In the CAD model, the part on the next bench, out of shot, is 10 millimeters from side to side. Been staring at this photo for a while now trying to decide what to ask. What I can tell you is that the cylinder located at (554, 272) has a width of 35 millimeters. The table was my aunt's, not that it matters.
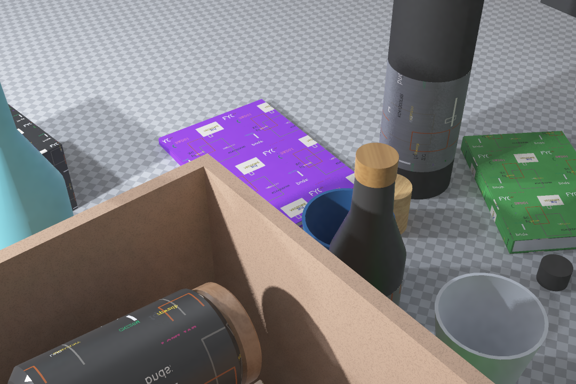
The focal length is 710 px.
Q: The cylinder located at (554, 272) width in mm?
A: 35 millimeters
